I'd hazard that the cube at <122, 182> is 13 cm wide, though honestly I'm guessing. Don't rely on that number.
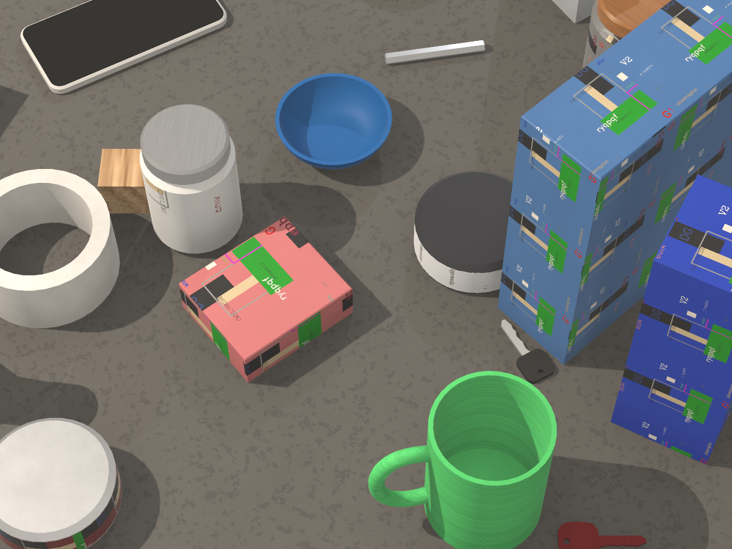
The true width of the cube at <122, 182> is 3.1 cm.
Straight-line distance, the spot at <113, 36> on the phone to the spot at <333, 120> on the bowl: 18.6 cm.
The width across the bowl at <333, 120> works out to 8.4 cm.
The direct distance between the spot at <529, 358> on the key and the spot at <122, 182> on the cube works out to 30.8 cm.
